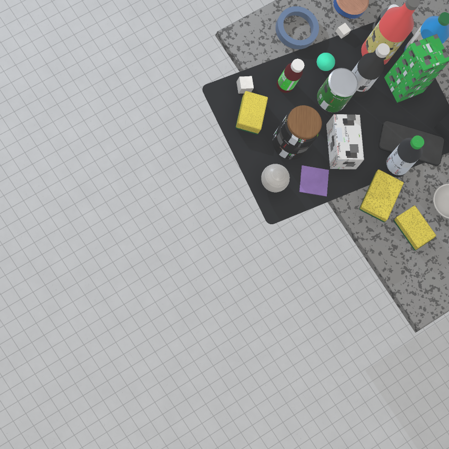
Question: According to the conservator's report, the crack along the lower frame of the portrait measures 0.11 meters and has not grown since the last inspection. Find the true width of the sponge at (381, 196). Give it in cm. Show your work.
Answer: Distance from the camera ≈ 439.2 cm
Opposite edges: (367, 189), (394, 201)
Size in the image = √((394 - 367)² + (201 - 189)²) = 30 px
Focal length ≈ 1840 px
Physical size = distance from the camera · size in the image / focal length = 439.2 · 30 / 1840 = 7.2 cm
